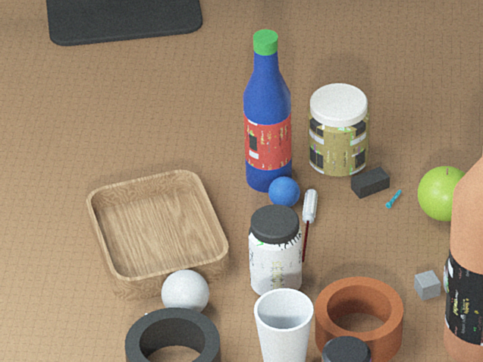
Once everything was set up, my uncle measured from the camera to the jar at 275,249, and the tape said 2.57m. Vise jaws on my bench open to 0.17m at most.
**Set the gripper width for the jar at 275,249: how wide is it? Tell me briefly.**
0.07m

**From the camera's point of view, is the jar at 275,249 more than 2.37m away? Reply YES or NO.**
YES

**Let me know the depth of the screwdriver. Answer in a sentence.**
The depth is 2.75m.

